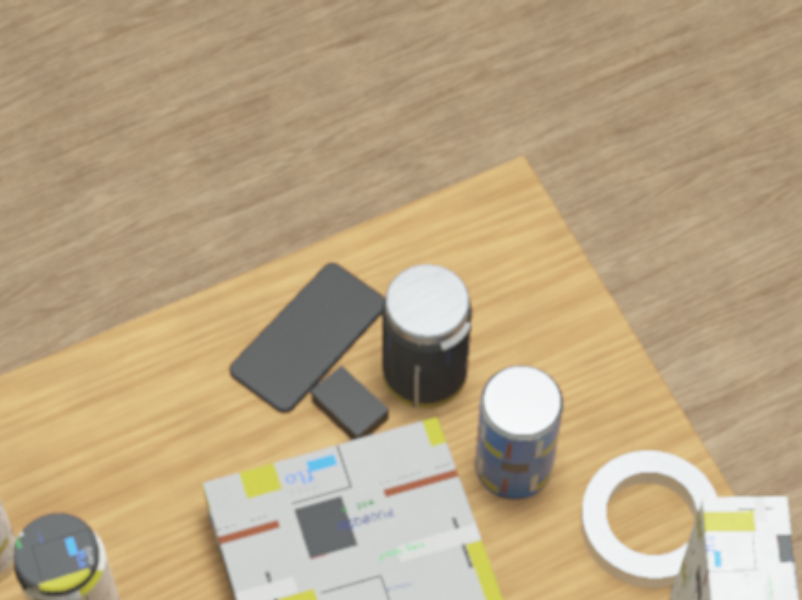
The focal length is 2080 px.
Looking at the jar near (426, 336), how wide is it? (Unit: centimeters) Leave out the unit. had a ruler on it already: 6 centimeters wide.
6

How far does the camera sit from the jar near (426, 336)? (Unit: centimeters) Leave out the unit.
139

